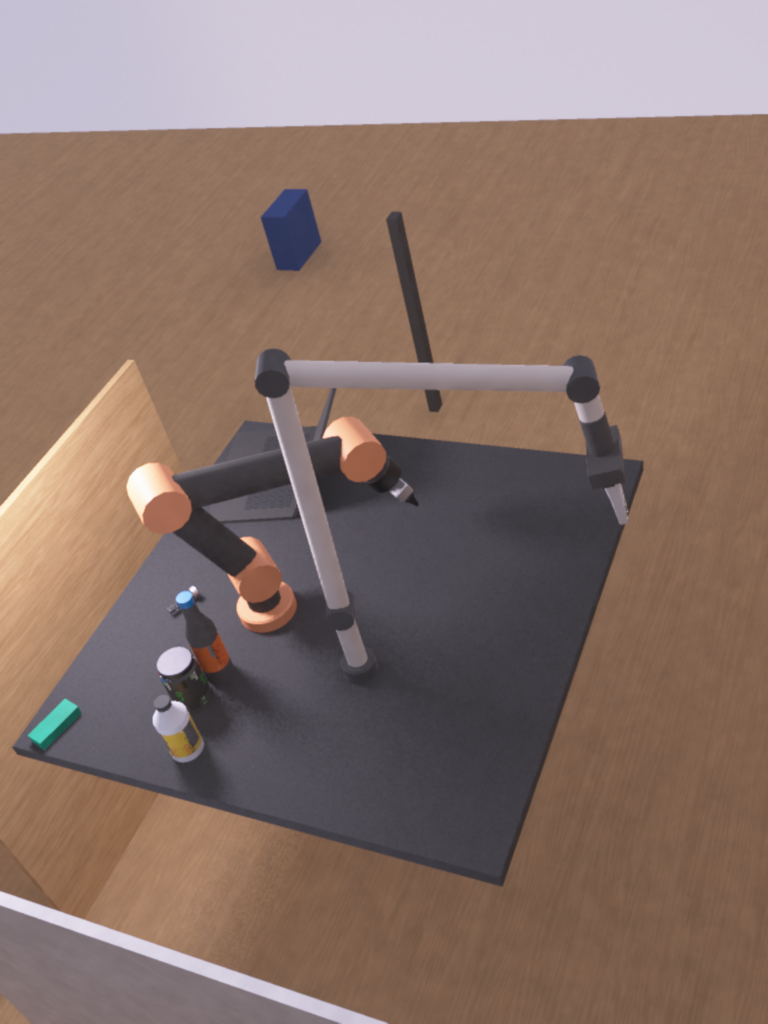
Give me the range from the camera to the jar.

2.11 metres

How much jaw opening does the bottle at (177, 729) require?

0.06 metres

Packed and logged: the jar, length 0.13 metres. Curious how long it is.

0.13 metres

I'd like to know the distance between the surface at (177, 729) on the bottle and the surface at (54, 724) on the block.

0.34 metres

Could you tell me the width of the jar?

0.08 metres

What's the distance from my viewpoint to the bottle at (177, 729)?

2.09 metres

